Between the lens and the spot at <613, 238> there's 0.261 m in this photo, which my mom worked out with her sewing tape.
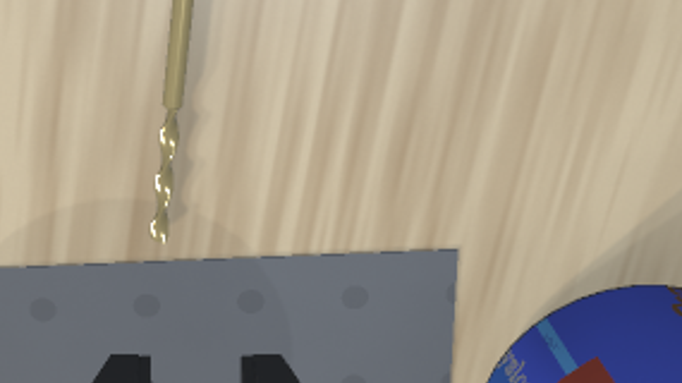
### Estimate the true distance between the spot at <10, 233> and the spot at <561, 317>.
0.13 m

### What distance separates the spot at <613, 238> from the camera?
0.261 m

